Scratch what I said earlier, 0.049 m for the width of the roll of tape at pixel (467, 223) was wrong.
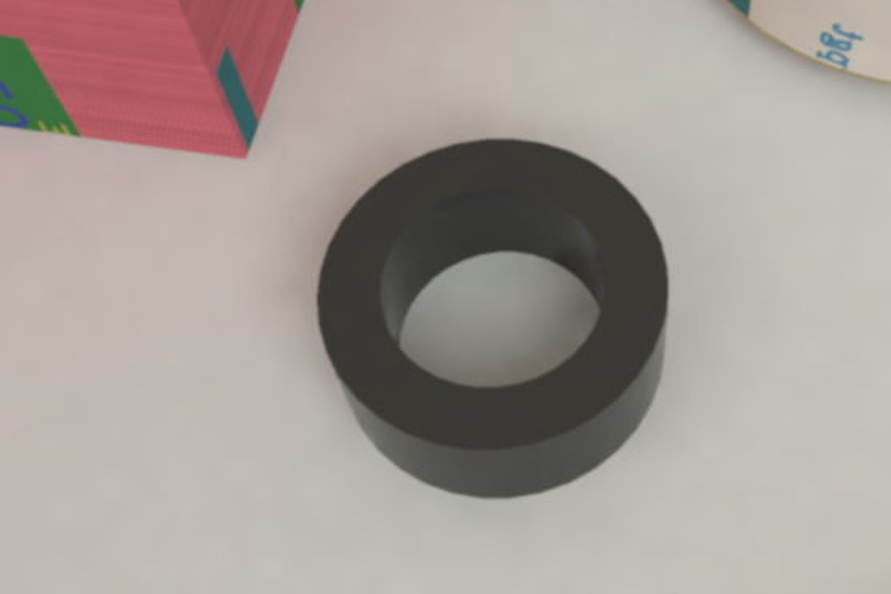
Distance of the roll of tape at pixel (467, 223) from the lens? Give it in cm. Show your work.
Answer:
Physical span ~ 4.9 cm
Edges: (319, 318), (666, 318)
Apparent span = 666 - 319 = 347 px
Focal length ~ 1320 px
Distance from the camera = focal length * physical span / apparent span = 1320 * 4.9 / 347 = 18.6 cm
